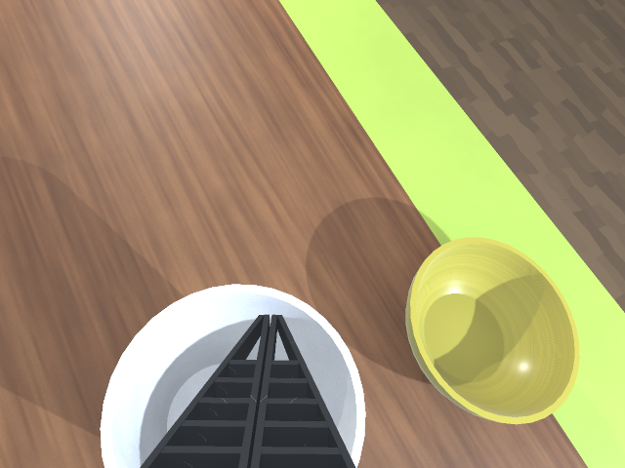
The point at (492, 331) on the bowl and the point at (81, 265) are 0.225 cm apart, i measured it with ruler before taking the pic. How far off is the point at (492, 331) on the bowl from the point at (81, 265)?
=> Roughly 0.225m. The 0.225 cm figure must have the wrong number or unit.
